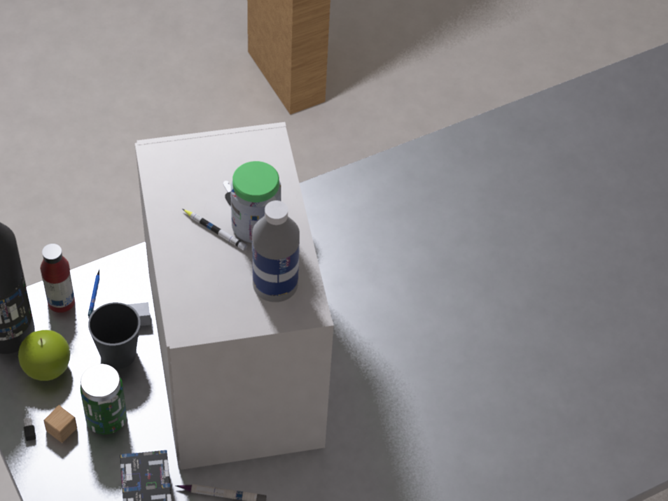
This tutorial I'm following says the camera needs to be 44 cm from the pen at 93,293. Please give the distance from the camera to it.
243 cm.
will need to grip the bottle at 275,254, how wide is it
6 cm.
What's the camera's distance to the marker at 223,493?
221 cm.
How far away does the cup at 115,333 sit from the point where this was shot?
237 cm.
